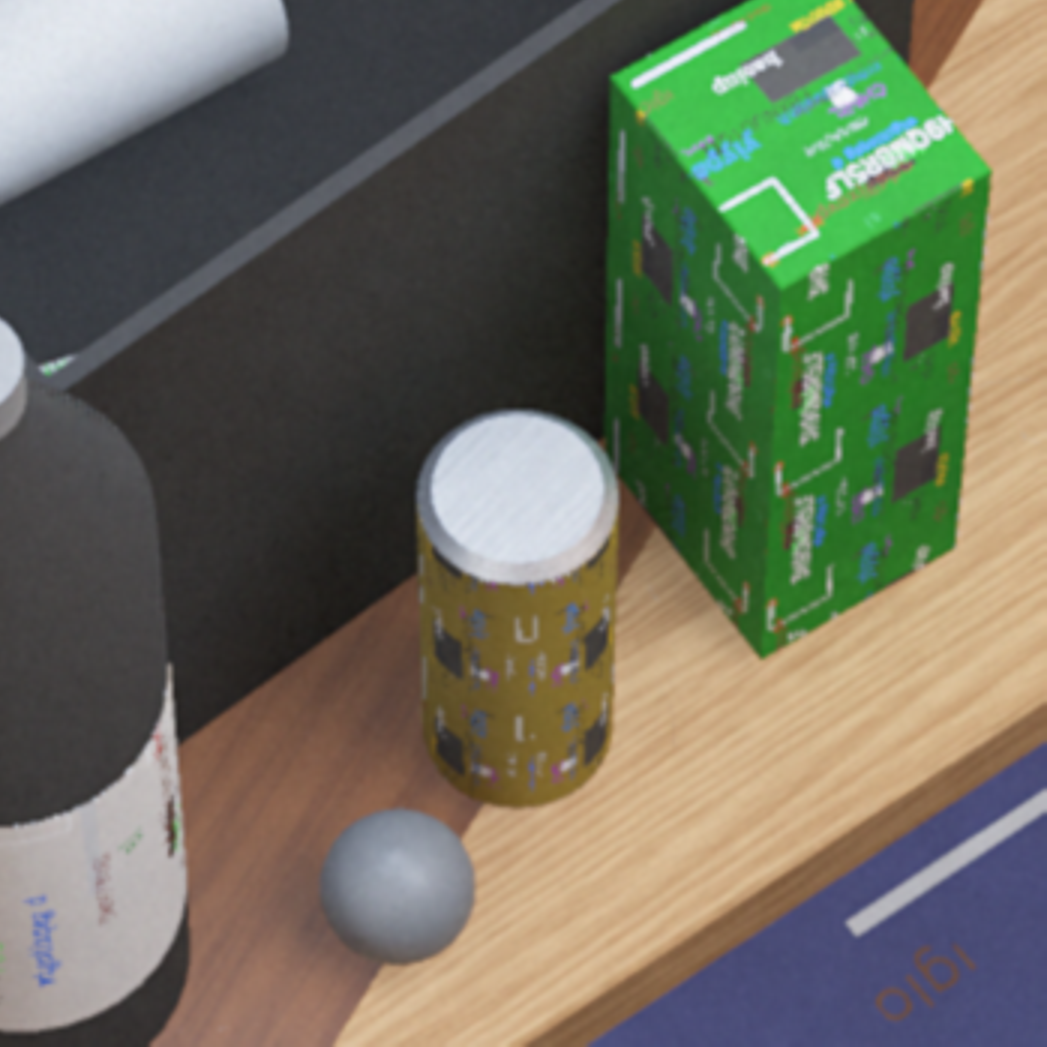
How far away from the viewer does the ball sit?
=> 2.06 m.
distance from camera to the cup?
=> 2.18 m.
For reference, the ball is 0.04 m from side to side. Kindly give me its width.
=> 0.04 m.
